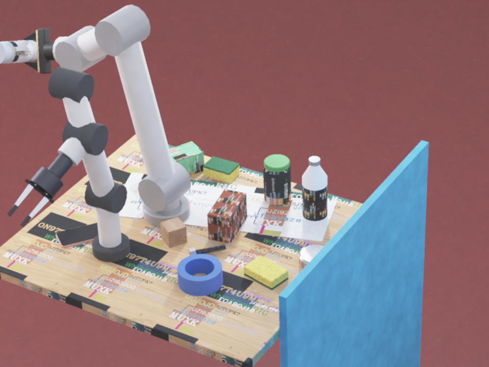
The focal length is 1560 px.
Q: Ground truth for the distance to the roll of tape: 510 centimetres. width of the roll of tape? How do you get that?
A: Depth ≈ 510.0 cm (given)
Edge pixels: (178, 276), (222, 273)
Size in the image = √((222 - 178)² + (276 - 273)²) = 44 px
Actual size = depth · size in the image / focal length = 510.0 · 44 / 1560 = 14.4 cm
